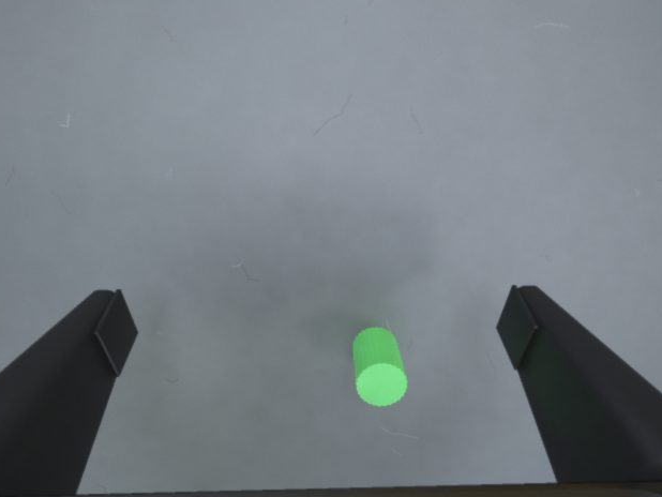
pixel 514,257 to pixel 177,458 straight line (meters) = 0.146
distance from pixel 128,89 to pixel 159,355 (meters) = 0.088
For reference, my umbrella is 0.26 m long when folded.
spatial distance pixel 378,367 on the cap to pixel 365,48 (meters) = 0.092
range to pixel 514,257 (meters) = 0.136
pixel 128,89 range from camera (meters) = 0.12
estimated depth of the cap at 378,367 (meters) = 0.125
